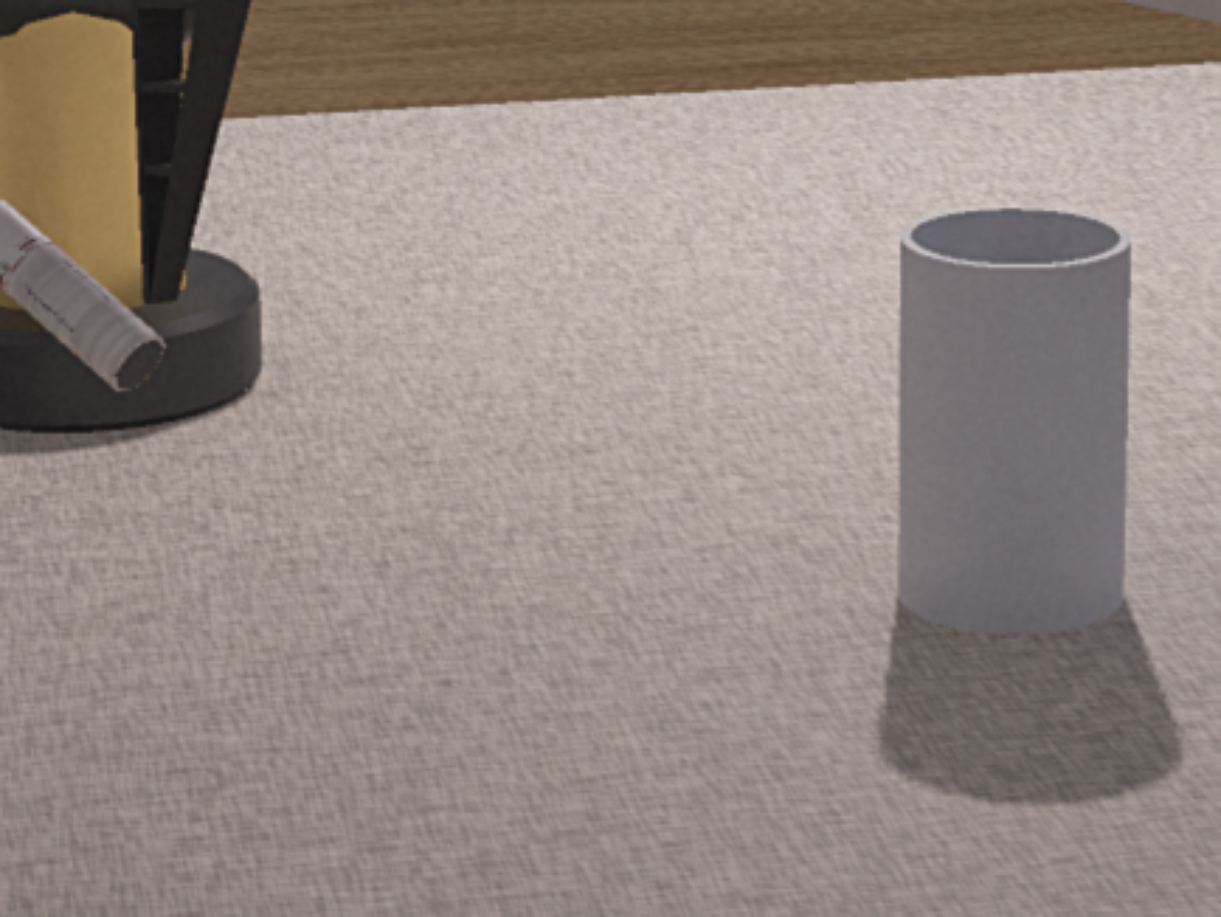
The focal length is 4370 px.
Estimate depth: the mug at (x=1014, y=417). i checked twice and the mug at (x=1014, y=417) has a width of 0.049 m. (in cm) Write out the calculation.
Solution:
Actual size = 4.9 cm (given)
Endpoints: (901, 417), (1126, 420)
Size in the image = sqrt((1126 - 901)^2 + (420 - 417)^2) = 225 px
Depth = focal length * actual size / size in the image = 4370 * 4.9 / 225 = 95.2 cm
